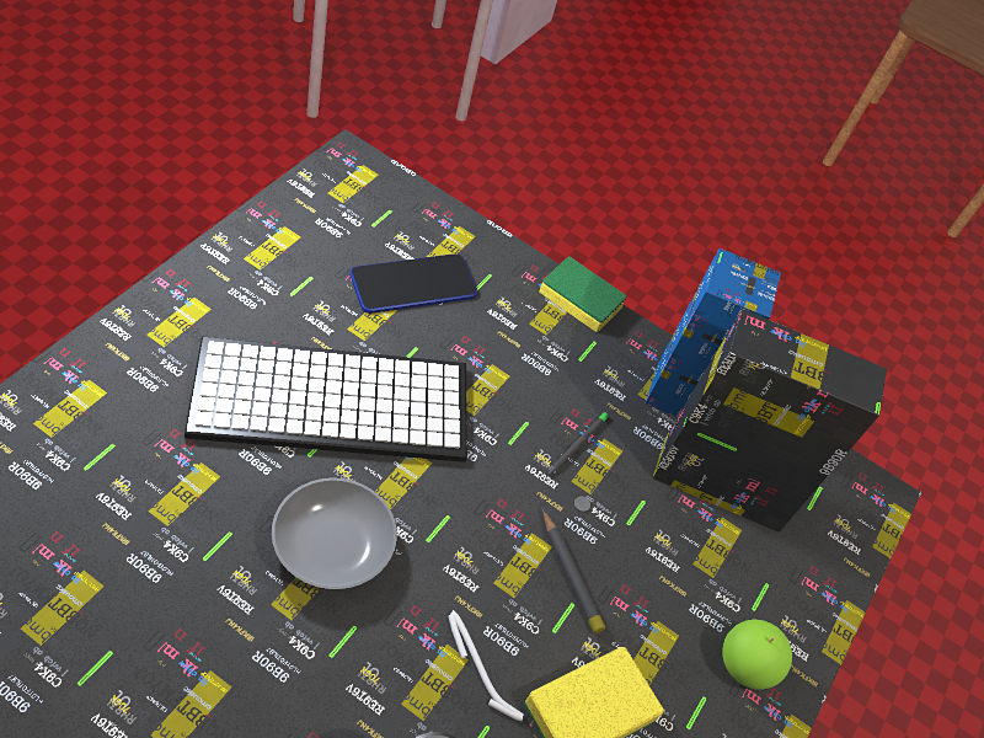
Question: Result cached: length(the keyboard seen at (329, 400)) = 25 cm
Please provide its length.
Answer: 25 cm

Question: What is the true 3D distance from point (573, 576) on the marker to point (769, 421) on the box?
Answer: 21.3 cm

